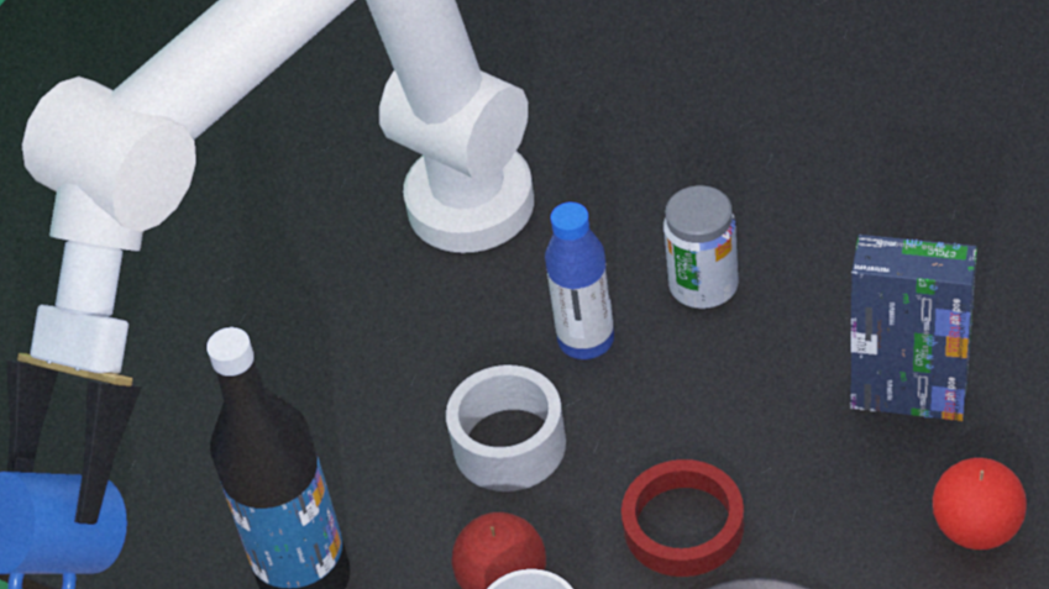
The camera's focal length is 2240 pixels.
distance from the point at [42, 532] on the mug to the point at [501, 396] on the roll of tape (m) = 0.42
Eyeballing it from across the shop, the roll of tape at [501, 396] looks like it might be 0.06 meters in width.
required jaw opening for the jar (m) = 0.06
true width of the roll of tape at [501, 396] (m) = 0.09
